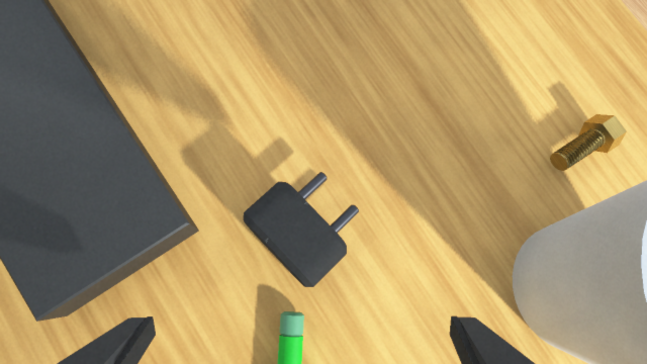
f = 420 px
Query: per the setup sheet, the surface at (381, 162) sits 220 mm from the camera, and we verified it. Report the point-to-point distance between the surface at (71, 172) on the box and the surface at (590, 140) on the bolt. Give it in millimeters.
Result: I get 254 millimeters.
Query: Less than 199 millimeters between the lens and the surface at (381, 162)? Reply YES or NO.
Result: NO.
